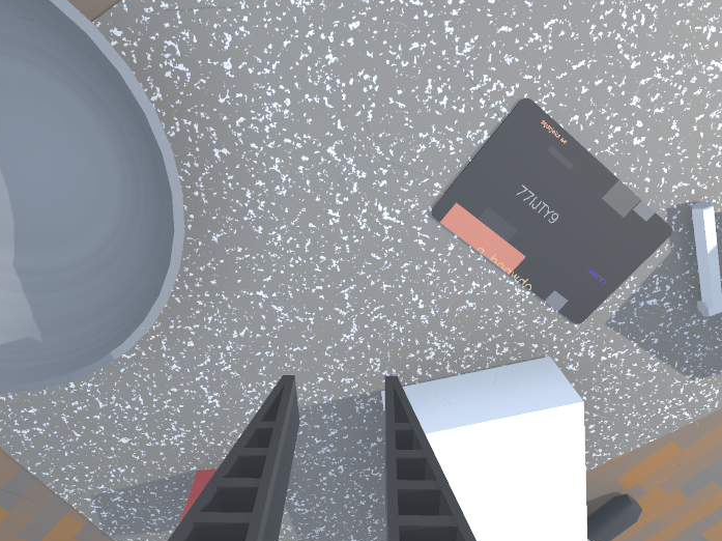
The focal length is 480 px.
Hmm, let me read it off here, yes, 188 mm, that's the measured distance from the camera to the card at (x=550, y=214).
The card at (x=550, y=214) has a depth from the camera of 188 mm.
